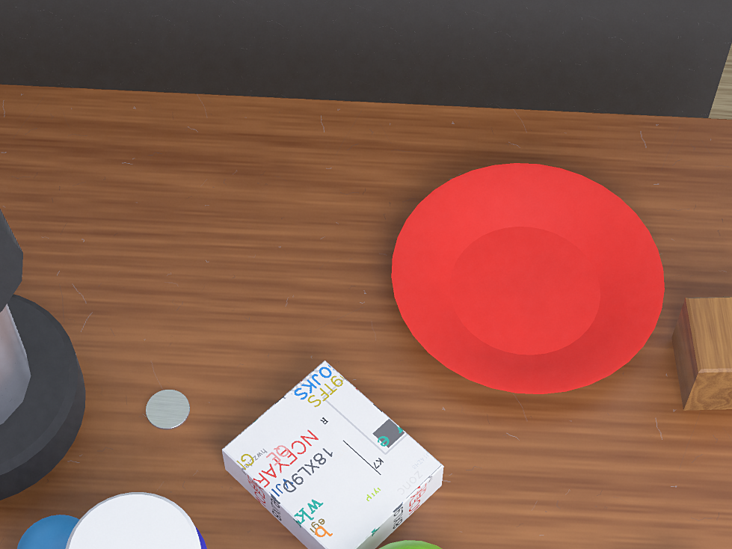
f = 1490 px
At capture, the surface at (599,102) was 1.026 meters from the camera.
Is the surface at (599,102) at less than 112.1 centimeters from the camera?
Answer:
yes
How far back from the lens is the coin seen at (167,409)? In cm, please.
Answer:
roughly 72.8 centimeters
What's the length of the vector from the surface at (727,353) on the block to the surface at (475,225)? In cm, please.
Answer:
roughly 15.2 centimeters
